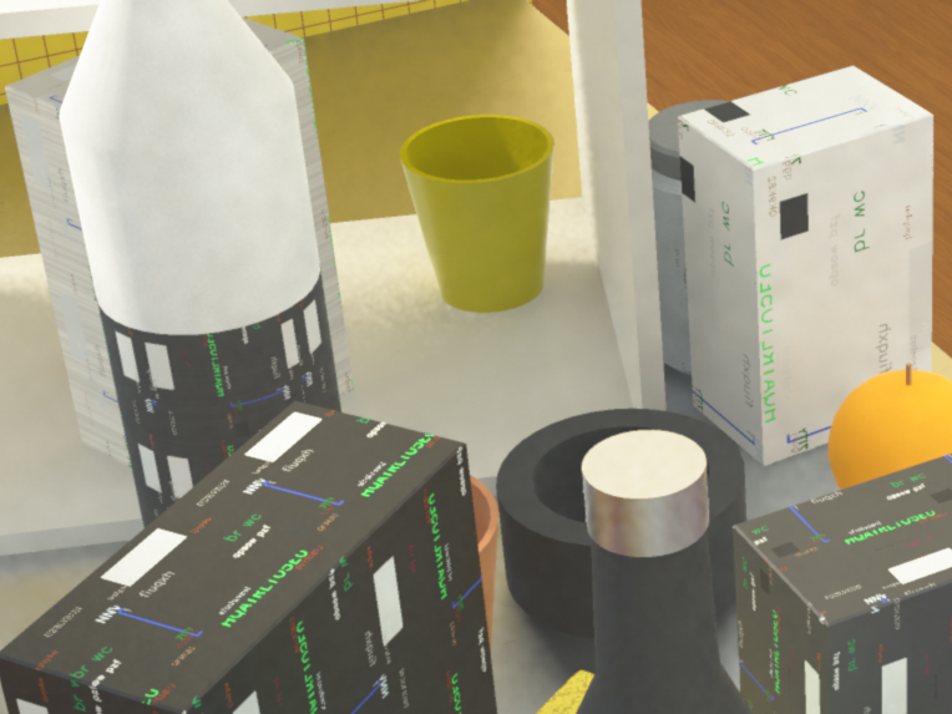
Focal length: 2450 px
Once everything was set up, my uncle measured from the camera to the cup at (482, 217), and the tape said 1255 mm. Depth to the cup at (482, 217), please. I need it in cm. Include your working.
Depth ≈ 125.5 cm, as given
So the depth is 125.5 cm.
